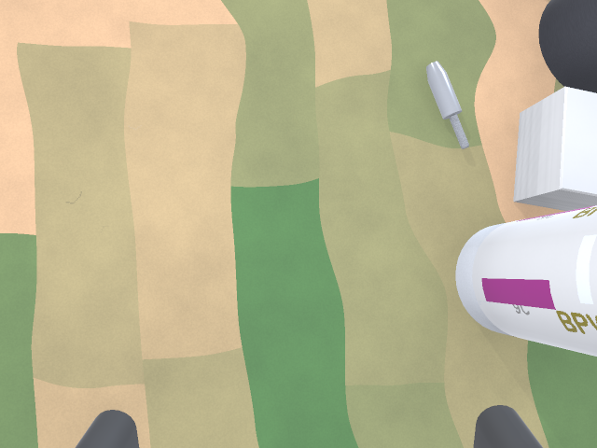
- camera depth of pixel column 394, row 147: 20.3 centimetres
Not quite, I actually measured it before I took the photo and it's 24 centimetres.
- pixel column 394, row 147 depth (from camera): 24 centimetres
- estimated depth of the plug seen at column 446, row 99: 23.6 centimetres
